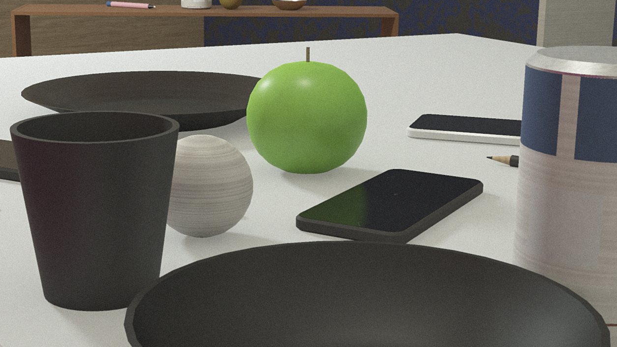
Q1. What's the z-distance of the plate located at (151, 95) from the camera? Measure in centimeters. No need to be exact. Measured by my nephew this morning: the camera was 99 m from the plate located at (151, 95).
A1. It looks closer to 99 centimetres, so I'd double-check that 99 m.

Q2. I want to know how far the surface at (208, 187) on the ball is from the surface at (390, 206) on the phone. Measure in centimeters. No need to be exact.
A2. 12 centimetres.

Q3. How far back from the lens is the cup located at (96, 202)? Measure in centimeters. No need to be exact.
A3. 45 centimetres.

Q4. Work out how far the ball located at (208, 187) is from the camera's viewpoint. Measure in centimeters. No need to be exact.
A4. 55 centimetres.

